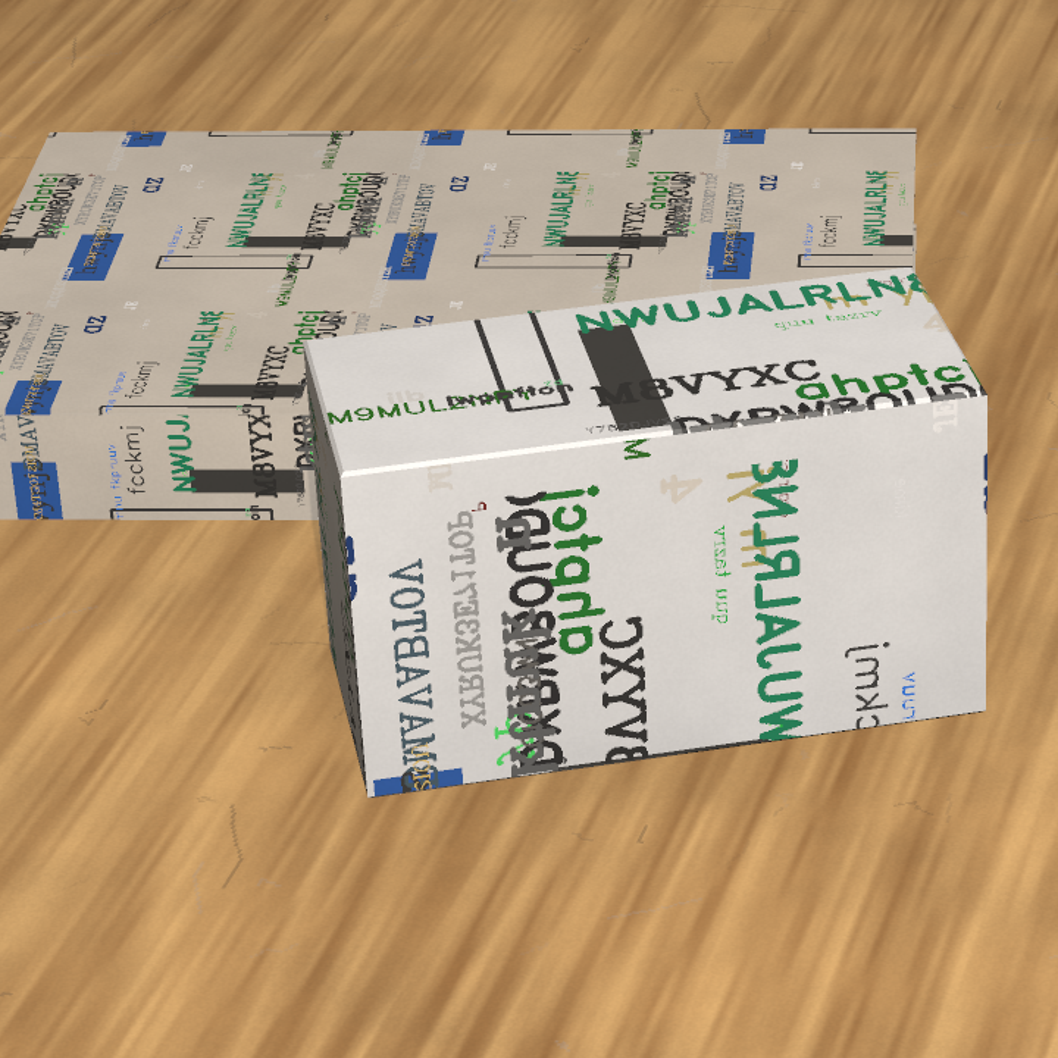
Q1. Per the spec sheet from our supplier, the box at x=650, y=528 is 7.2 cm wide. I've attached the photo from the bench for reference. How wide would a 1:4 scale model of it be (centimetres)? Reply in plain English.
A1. Going by the figure you gave, it's 1.8 cm.

